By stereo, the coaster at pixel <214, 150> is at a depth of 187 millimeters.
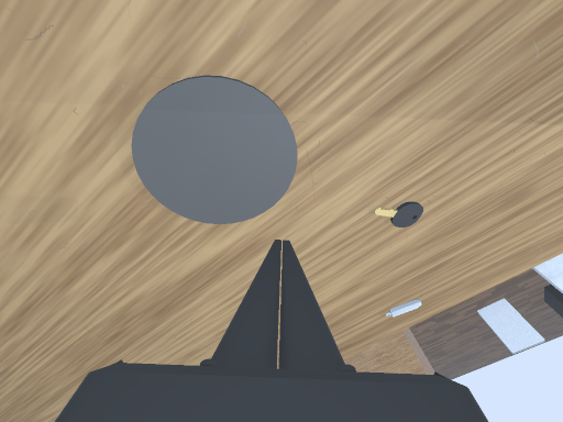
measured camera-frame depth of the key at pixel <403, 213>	271 millimeters.
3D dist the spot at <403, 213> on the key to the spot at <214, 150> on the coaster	207 millimeters.
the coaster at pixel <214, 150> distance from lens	187 millimeters.
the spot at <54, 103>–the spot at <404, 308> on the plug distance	487 millimeters.
